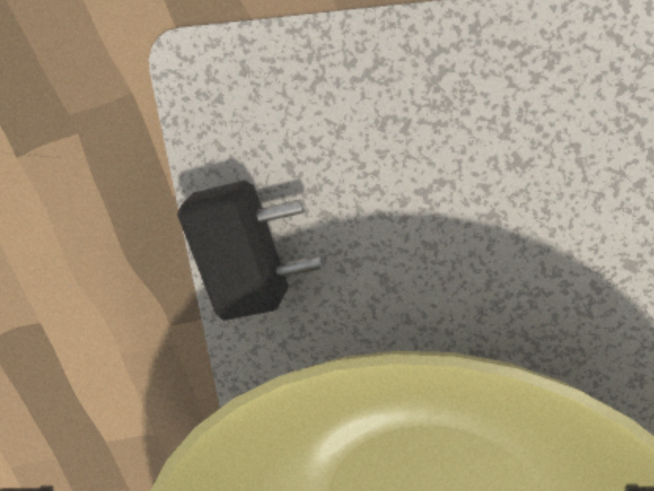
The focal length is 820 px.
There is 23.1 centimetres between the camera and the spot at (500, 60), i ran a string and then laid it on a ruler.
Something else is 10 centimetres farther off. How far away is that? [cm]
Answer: 33.1
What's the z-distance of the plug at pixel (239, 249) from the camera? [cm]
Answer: 25
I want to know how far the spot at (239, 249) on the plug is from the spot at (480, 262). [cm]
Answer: 7.4
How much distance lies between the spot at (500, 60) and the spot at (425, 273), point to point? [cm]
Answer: 6.9
